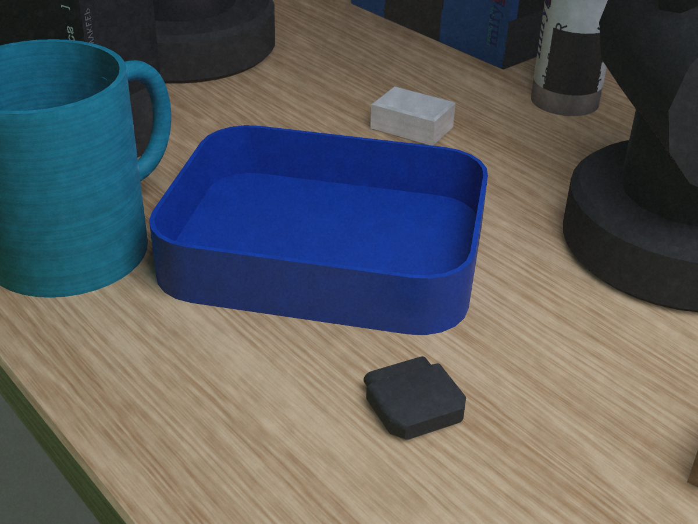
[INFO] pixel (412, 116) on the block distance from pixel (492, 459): 0.27m.
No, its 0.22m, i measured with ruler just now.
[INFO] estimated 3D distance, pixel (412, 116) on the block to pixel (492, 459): 0.22m.
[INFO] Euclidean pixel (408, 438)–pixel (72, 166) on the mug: 0.16m.
